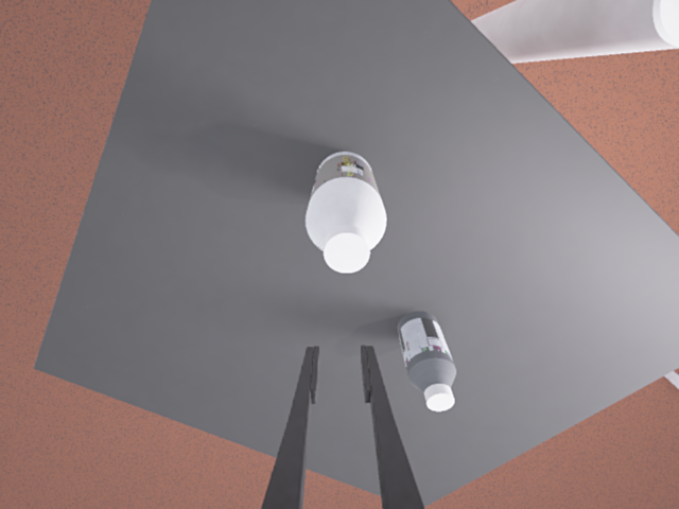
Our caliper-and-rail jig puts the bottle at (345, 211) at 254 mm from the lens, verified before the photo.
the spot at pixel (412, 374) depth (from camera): 434 mm
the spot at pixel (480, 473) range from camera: 760 mm
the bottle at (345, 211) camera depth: 254 mm
